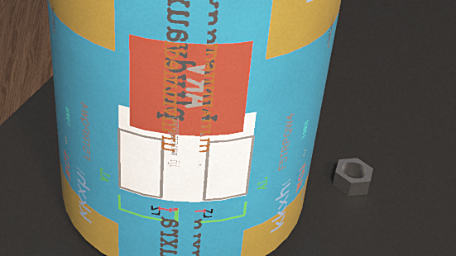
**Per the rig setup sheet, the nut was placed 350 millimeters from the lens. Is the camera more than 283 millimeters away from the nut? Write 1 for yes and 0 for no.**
1

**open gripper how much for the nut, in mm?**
17 millimeters.

